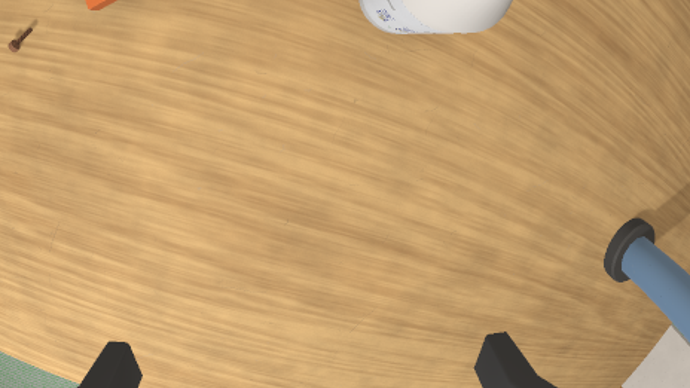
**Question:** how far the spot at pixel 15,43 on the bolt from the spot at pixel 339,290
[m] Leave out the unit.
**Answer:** 0.397

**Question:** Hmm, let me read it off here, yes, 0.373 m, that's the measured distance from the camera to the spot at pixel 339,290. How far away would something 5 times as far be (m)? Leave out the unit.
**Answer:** 1.865

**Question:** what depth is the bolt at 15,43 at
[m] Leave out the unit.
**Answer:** 0.221

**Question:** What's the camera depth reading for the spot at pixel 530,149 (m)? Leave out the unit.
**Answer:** 0.339

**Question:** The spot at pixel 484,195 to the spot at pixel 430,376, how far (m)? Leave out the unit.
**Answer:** 0.26

